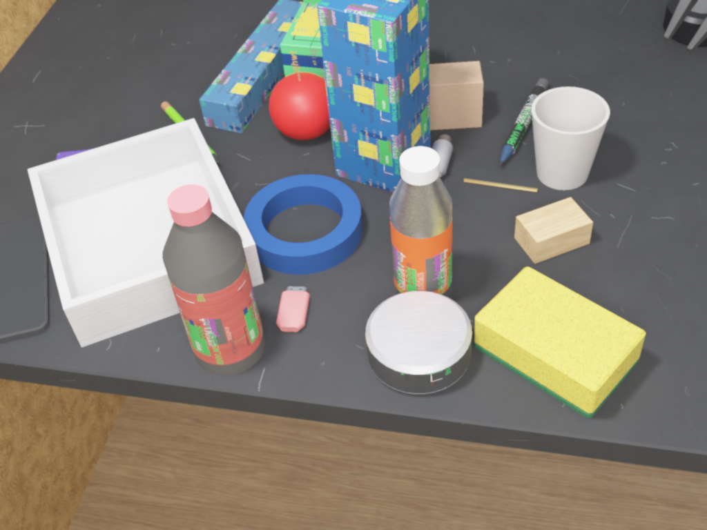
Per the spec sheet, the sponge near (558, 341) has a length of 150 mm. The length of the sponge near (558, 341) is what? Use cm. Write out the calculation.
True size = 15.0 cm (your figure)
There's nothing to calculate: the length is 15.0 cm.
